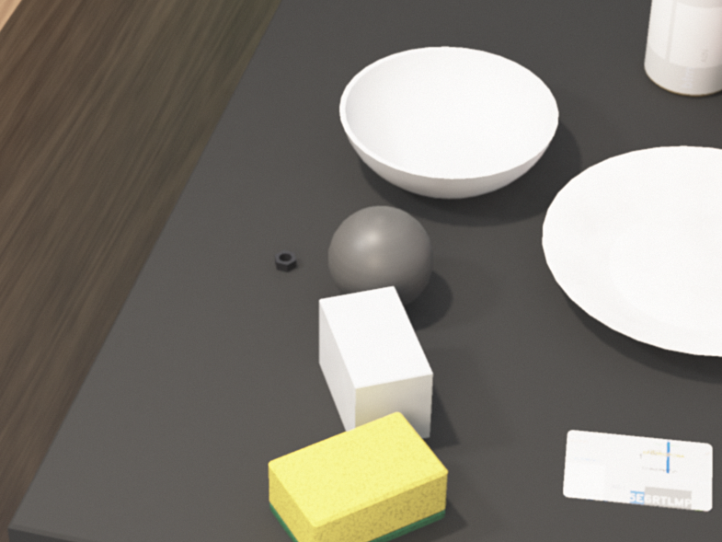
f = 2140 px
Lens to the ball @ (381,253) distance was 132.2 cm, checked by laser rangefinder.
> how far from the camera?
132.2 cm
